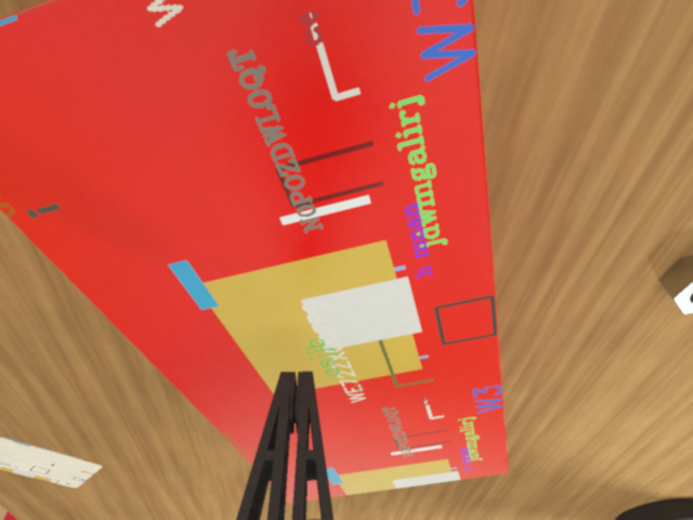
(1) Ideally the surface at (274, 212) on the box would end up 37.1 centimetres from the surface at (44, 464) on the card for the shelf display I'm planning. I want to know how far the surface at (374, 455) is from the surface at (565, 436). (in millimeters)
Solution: 186
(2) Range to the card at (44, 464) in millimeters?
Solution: 322
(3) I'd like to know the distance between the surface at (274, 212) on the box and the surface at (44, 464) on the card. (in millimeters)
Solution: 339
